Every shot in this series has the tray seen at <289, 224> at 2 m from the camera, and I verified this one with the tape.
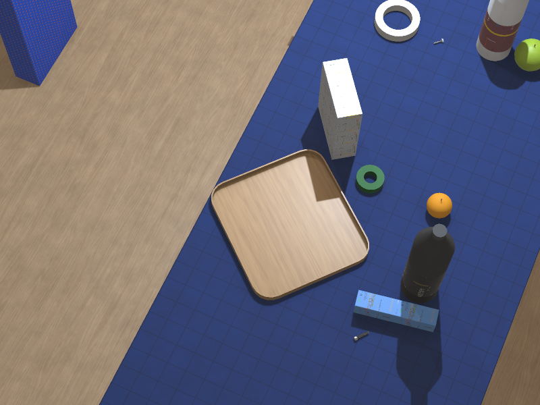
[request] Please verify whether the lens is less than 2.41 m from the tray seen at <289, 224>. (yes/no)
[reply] Yes.
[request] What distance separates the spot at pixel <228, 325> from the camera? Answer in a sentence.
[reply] The camera sees the spot at pixel <228, 325> at a depth of 1.92 m.
